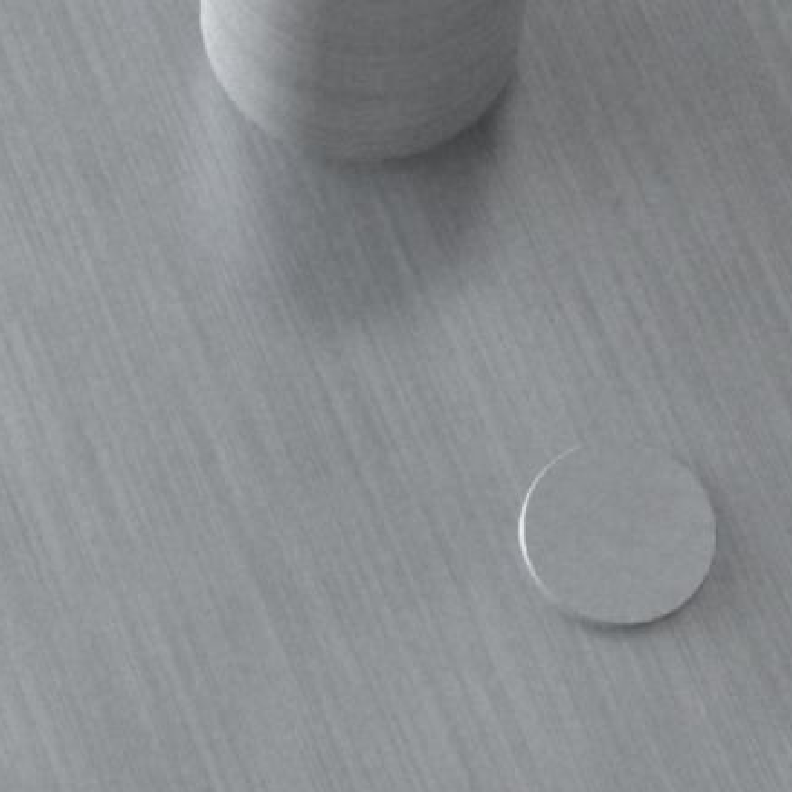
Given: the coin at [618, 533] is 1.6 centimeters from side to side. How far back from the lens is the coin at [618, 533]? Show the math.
Actual span = 1.6 cm (given)
Edge pixels: (521, 534), (716, 534)
Span in pixels = 716 - 521 = 195 px
Focal length ≈ 3510 px
Distance from the camera = focal length · actual span / span in pixels = 3510 · 1.6 / 195 = 28.8 cm
